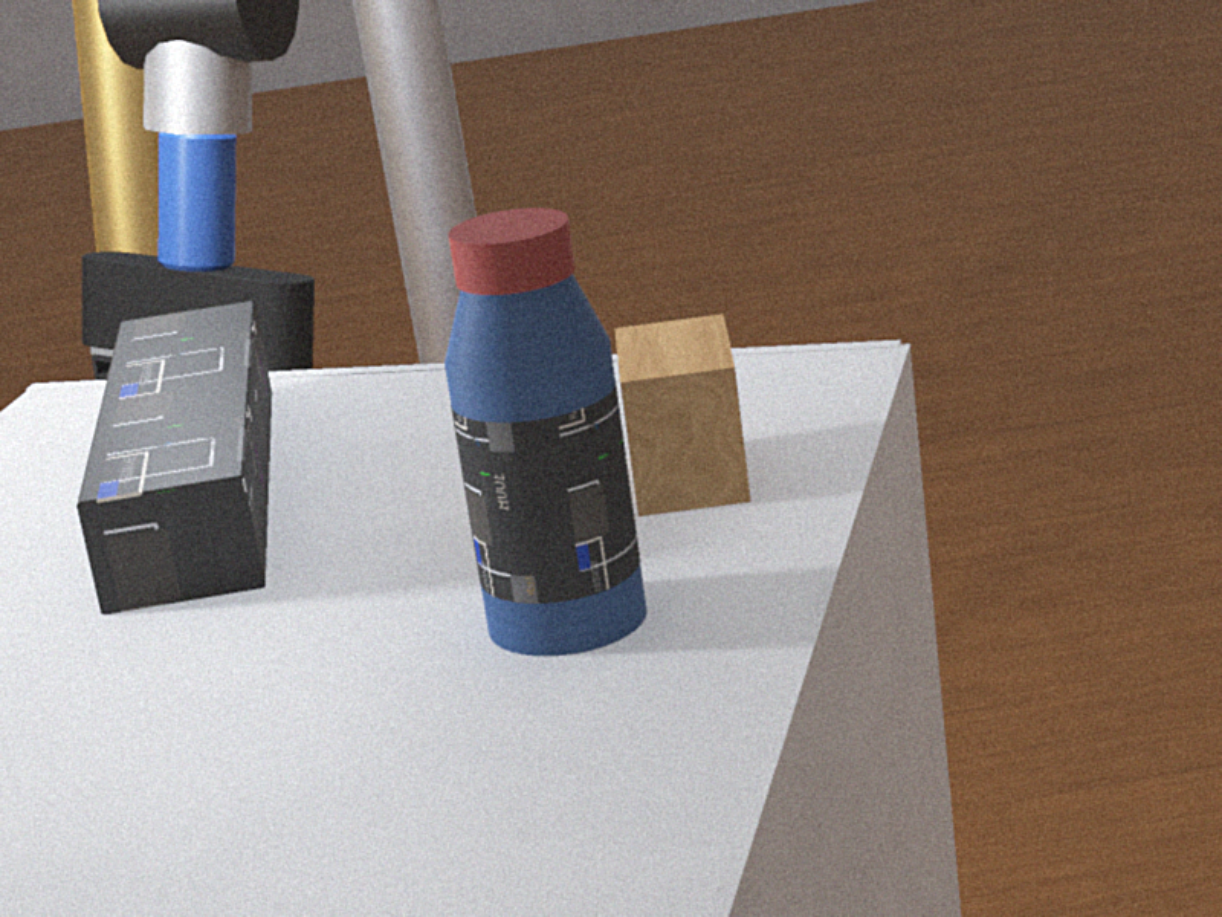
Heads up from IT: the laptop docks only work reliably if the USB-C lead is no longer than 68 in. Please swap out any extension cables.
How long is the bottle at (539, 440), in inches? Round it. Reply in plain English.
Estimated 4 in.

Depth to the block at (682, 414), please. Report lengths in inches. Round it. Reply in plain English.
It's about 27 in away.

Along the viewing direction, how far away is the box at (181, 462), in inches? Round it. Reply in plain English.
27 in, roughly.

